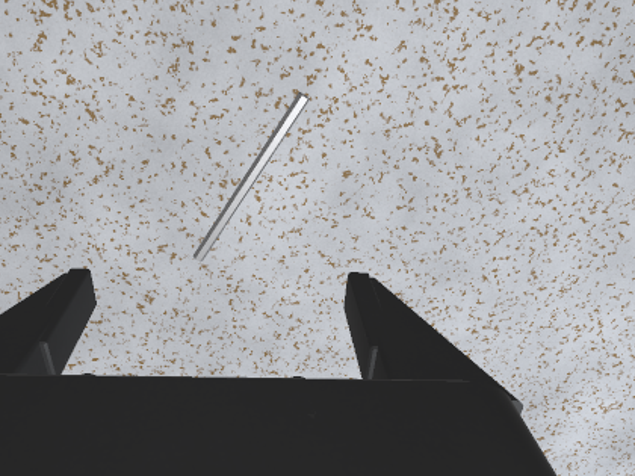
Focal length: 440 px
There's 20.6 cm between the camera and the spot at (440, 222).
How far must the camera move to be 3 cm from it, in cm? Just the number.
17.6
